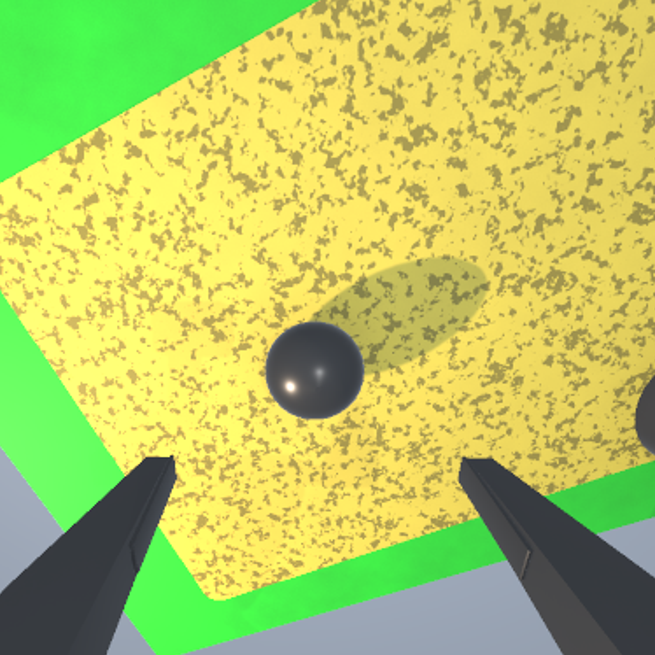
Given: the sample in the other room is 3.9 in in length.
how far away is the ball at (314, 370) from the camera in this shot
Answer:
Along the camera's viewing axis, the ball at (314, 370) is 7.8 in out.
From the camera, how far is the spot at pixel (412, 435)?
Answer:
The depth of the spot at pixel (412, 435) is 10.8 in.
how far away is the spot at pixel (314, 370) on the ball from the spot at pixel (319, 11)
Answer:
From the spot at pixel (314, 370) on the ball to the spot at pixel (319, 11) it is 7 in.
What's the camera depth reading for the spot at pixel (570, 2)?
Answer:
The range from the camera to the spot at pixel (570, 2) is 8.9 in.
